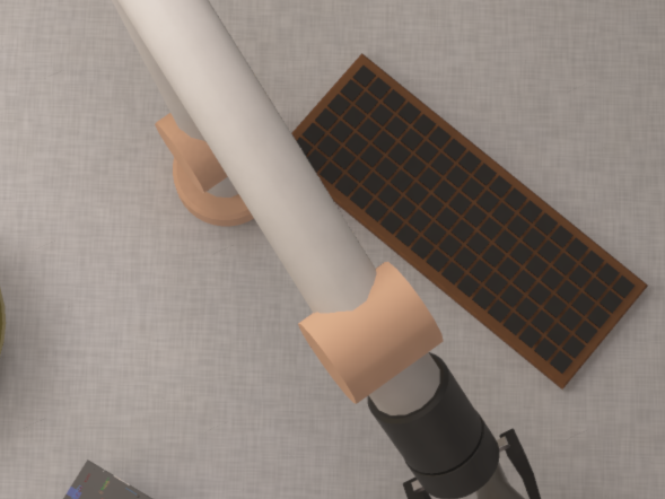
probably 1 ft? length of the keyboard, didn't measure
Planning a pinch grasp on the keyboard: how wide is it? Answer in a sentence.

My estimate is 0.4 ft.

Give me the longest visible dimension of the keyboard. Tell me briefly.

Roughly 1.2 ft.

